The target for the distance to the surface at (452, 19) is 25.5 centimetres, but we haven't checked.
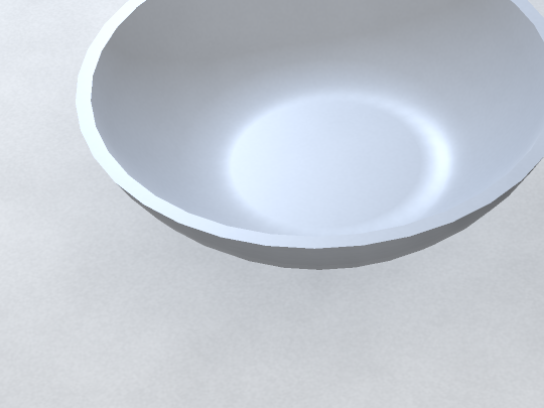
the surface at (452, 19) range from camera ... 33.8 centimetres
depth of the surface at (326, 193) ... 32 centimetres
